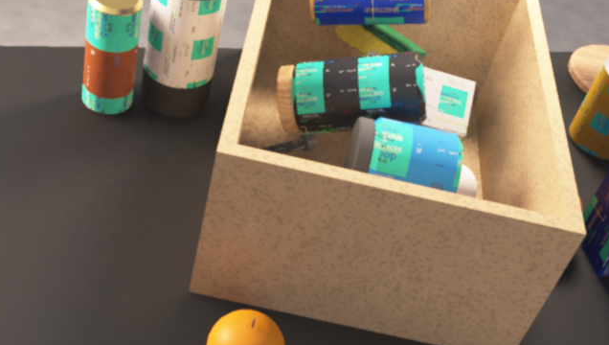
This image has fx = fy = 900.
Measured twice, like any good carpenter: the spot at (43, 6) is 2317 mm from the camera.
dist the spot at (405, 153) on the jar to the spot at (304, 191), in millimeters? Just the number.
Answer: 126
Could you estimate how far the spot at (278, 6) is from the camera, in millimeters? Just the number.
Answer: 1052
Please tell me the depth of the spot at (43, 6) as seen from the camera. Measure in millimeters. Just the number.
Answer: 2317
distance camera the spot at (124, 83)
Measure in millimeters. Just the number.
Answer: 937
